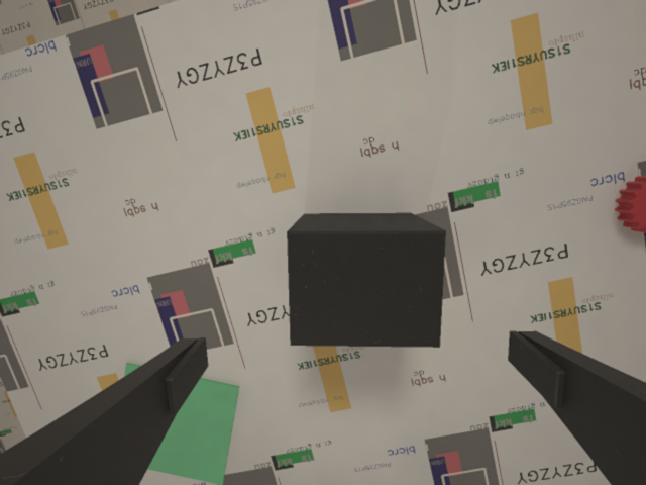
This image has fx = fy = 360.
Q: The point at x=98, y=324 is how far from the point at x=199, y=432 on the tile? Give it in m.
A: 0.116
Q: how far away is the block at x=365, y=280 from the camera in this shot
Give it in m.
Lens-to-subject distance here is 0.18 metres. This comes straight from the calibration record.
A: 0.18
